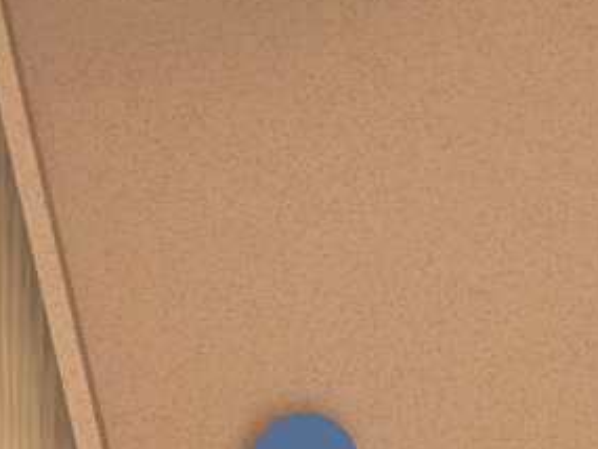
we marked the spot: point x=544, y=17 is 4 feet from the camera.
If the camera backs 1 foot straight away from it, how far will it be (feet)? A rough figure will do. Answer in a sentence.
That comes to 5 feet.

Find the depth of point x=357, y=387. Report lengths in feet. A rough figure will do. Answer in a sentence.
The depth is 4 feet.

